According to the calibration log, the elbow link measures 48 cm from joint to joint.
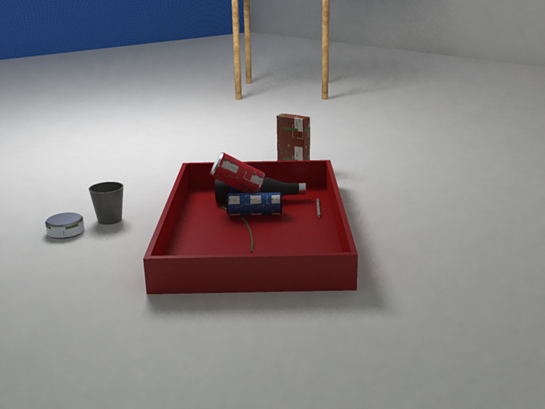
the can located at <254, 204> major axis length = 13 cm
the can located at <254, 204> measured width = 5 cm
